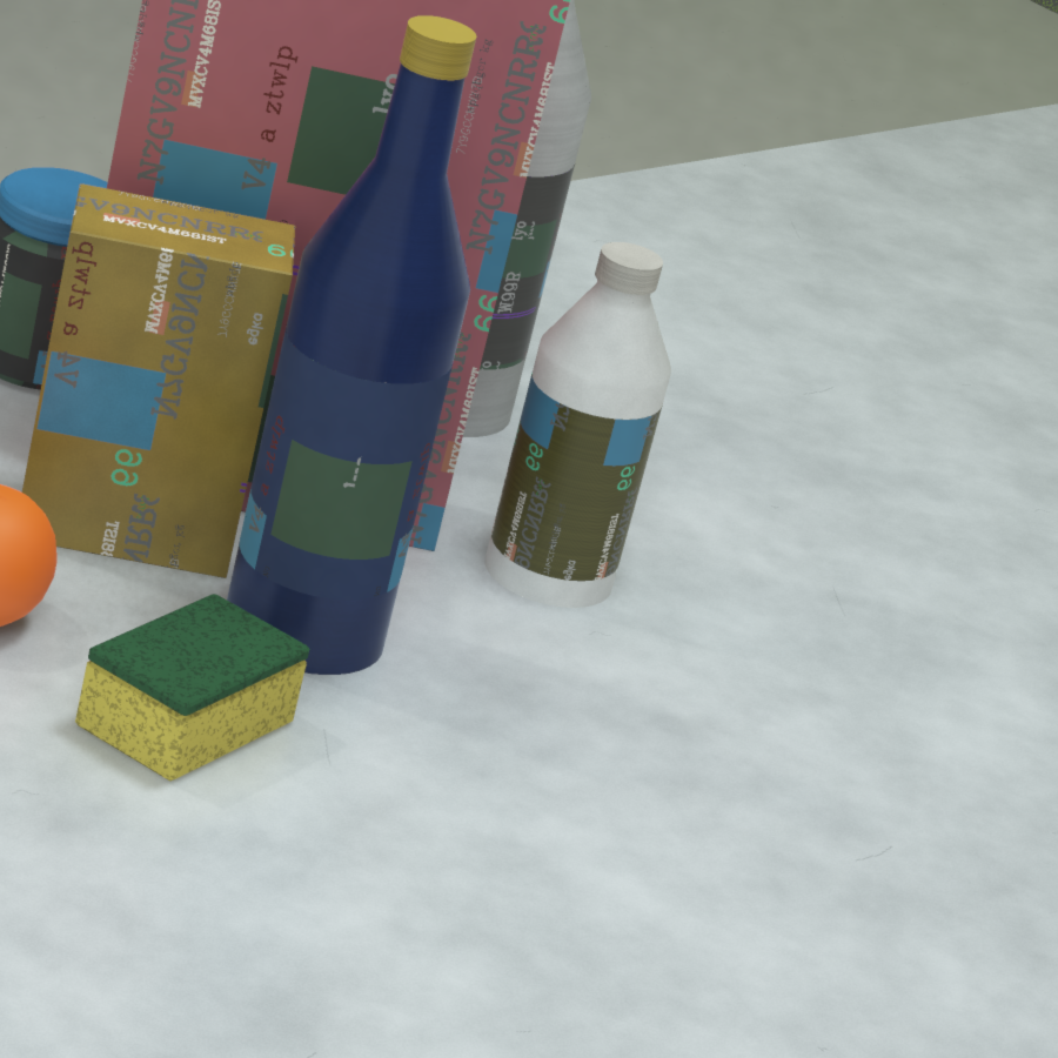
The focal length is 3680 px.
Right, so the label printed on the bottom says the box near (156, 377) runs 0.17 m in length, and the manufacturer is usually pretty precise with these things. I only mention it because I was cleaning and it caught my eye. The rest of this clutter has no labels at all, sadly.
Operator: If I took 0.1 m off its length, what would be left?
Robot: That comes to 0.07 m.
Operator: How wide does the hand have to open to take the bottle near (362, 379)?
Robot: 0.07 m wide.
